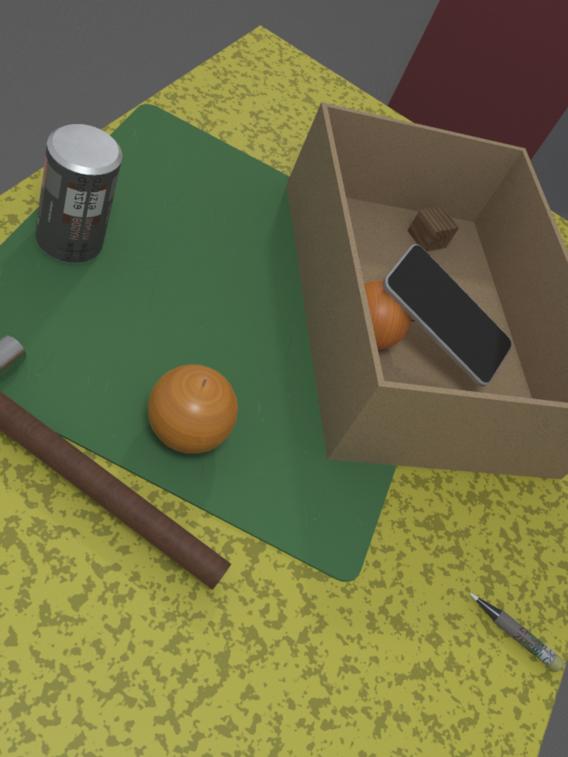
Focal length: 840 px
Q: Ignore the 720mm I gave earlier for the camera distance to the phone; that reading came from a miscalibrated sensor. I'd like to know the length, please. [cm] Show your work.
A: Distance from the camera ≈ 84.9 cm
Opposite edges: (397, 262), (498, 367)
Apparent size = √((498 - 397)² + (367 - 262)²) = 146 px
Actual size = distance from the camera × apparent size / focal length = 84.9 × 146 / 840 = 14.8 cm
